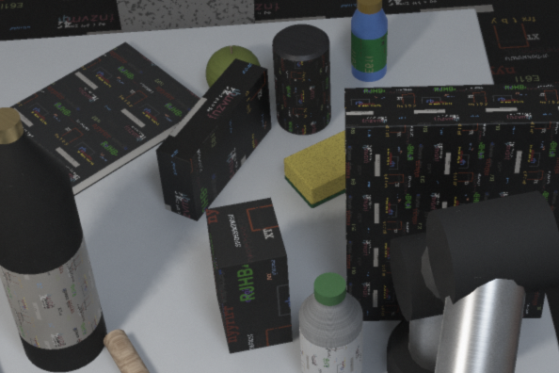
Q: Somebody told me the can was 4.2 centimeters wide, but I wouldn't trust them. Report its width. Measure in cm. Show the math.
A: Depth: about 144.4 cm
Endpoints: (275, 81), (329, 77)
Span in pixels = sqrt((329 - 275)^2 + (81 - 77)^2) = 54 px
Focal length: about 1250 px
Physical span = depth * span in pixels / focal length = 144.4 * 54 / 1250 = 6.2 cm
